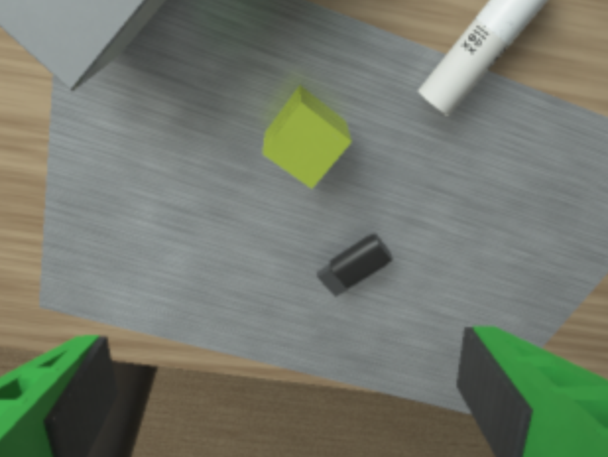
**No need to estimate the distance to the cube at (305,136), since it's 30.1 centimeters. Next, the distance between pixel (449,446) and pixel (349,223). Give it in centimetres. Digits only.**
212.9

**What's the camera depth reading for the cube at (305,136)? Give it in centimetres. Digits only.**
30.1

